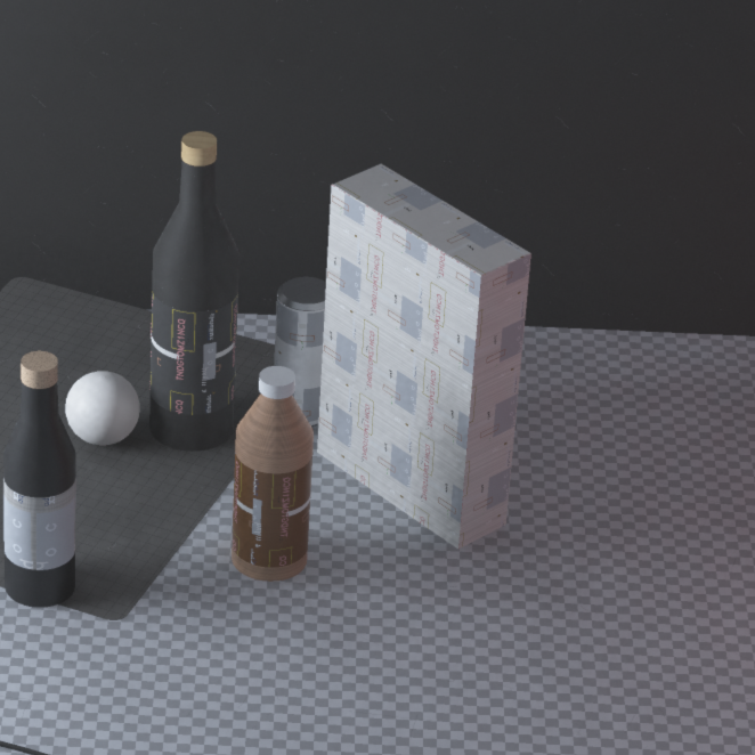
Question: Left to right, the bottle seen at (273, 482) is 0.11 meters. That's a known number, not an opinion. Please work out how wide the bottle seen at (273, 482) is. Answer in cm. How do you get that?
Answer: Real size ~ 11.0 cm (your figure)
No estimate is needed, so the answer is 11.0 cm.
